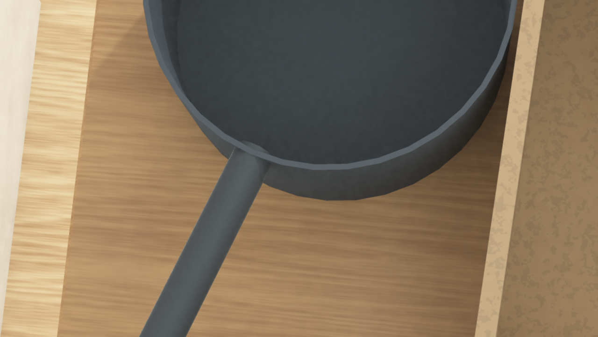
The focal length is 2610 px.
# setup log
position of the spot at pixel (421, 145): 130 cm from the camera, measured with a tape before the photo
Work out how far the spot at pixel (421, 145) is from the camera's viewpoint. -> 130 cm
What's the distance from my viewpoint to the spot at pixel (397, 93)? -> About 141 cm
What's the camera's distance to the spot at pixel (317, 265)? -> About 140 cm
